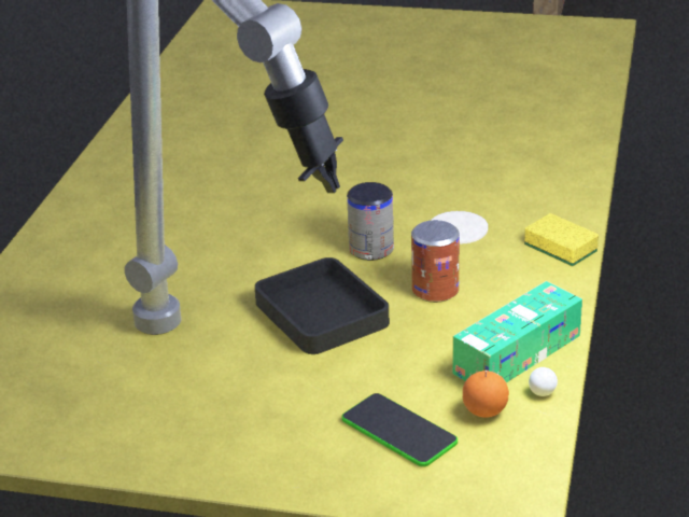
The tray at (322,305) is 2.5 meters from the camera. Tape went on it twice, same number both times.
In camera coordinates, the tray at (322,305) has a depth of 2.5 meters.
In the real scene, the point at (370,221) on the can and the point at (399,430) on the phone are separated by 0.5 meters, point to point.
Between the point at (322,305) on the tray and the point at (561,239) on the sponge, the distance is 0.45 meters.
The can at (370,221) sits 2.57 meters from the camera.
